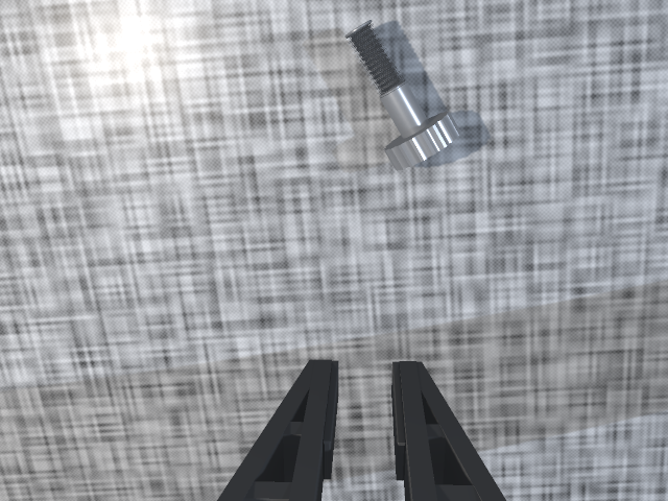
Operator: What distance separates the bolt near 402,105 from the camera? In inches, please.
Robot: About 12.3 in.
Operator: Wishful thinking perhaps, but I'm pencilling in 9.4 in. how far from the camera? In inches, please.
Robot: About 12.3 in.
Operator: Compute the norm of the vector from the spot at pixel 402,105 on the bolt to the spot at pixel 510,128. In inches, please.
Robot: About 2.6 in.
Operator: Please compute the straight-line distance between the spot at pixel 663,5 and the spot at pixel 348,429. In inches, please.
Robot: About 11.7 in.
